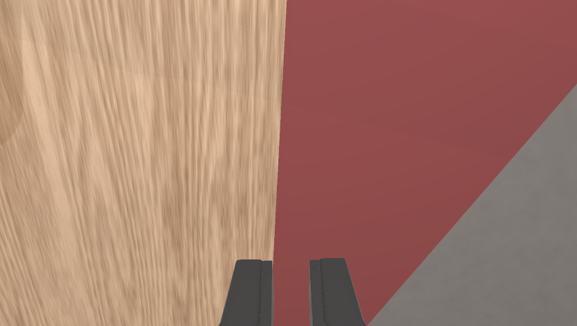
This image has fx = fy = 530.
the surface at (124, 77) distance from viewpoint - 26 cm.
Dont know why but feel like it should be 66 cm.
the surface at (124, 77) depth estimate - 26 cm.
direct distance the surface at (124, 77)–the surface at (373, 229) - 17 cm.
